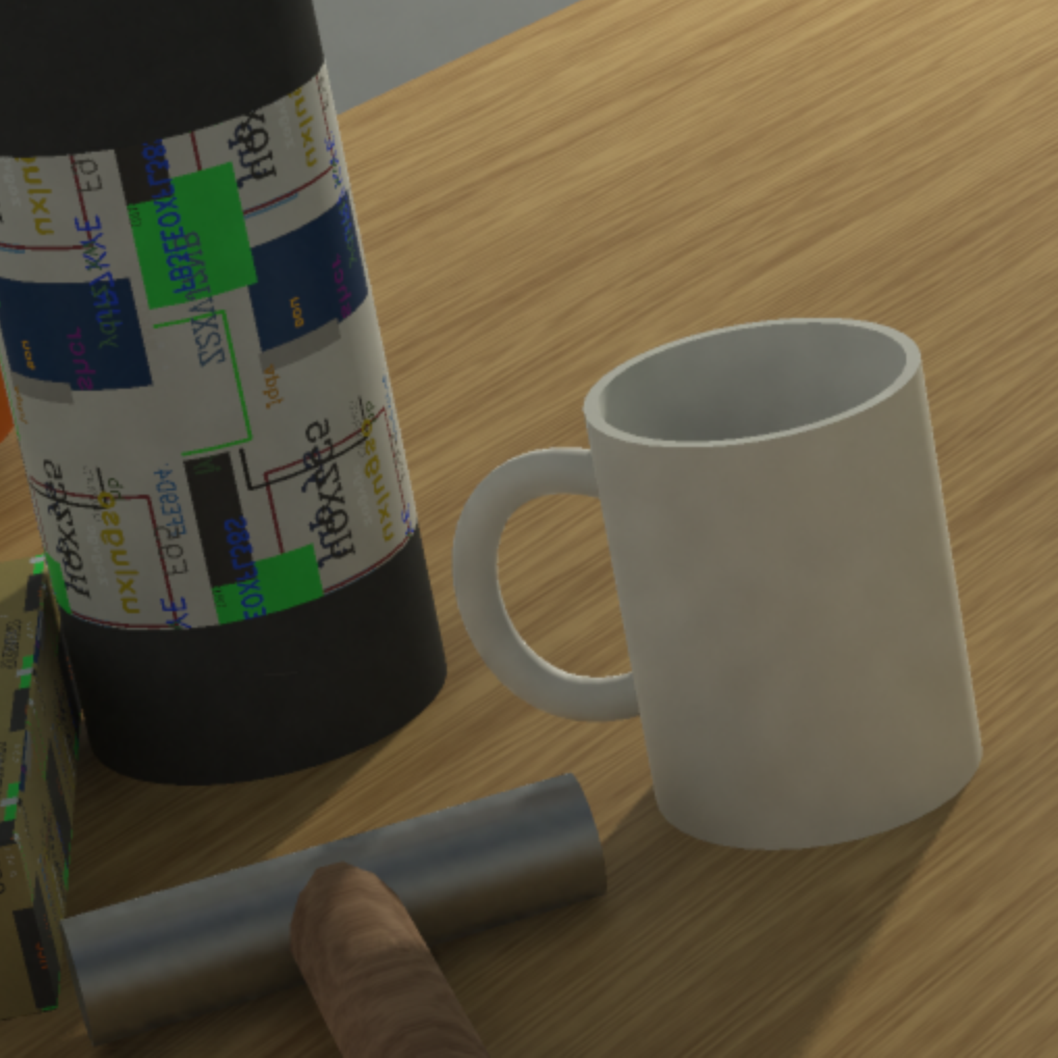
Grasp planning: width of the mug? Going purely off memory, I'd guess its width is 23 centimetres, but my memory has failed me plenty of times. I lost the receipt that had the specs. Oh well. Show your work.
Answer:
Depth ≈ 85.3 cm
Edges: (469, 634), (950, 558)
Span in pixels = sqrt((950 - 469)^2 + (634 - 558)^2) = 487 px
Focal length ≈ 3960 px
Real span = depth * span in pixels / focal length = 85.3 * 487 / 3960 = 10.5 cm
